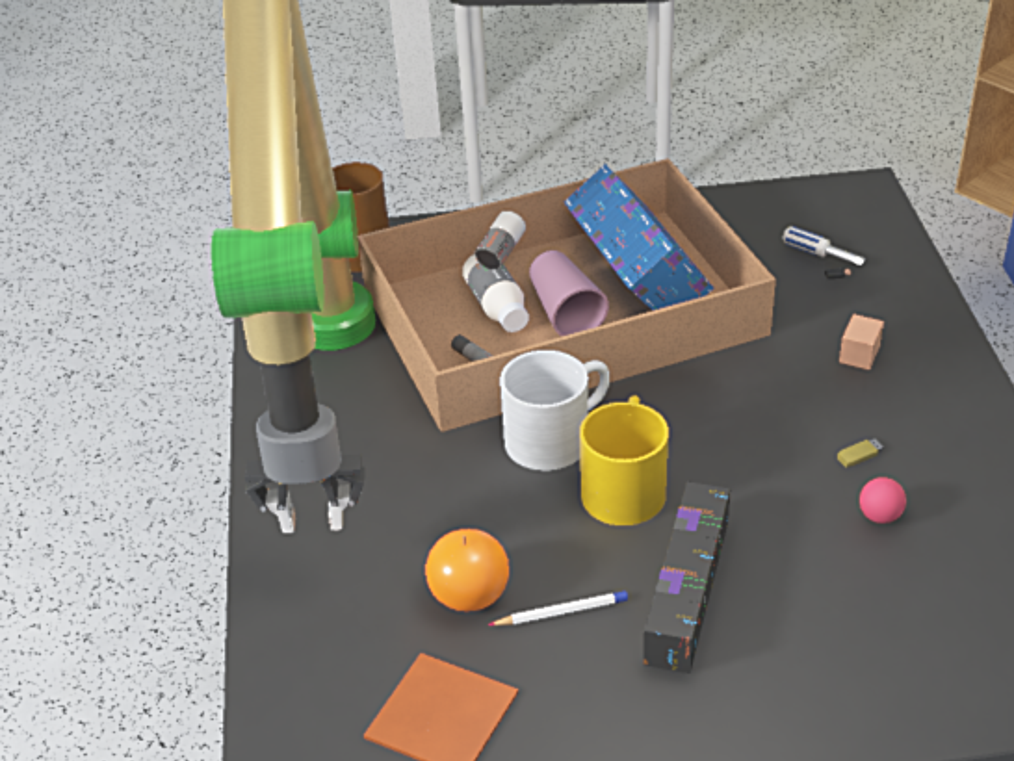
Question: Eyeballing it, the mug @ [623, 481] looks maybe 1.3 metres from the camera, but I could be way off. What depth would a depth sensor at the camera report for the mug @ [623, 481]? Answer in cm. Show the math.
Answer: Actual size ≈ 11.5 cm
Opposite edges: (624, 403), (624, 524)
Size in pixels = 524 − 403 = 121 px
Focal length ≈ 1480 px
Depth = focal length × actual size / size in pixels = 1480 × 11.5 / 121 = 140.7 cm
